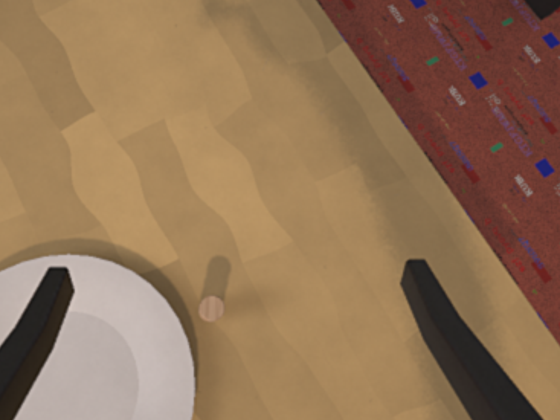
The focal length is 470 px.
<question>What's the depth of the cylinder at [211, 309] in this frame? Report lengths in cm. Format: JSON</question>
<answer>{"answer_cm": 41.7}</answer>
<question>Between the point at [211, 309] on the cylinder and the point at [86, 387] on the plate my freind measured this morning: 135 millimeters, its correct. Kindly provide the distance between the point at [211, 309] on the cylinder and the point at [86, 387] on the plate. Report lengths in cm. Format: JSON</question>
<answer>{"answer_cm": 13.5}</answer>
